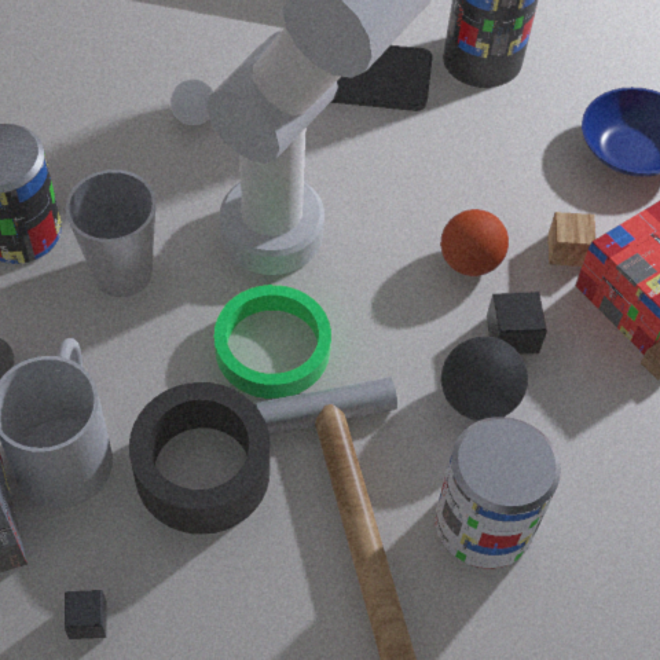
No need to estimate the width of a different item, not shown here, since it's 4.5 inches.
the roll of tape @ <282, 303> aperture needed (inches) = 4
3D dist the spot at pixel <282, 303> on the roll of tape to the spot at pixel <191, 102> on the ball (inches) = 9
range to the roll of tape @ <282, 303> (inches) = 41
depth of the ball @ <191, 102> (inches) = 45
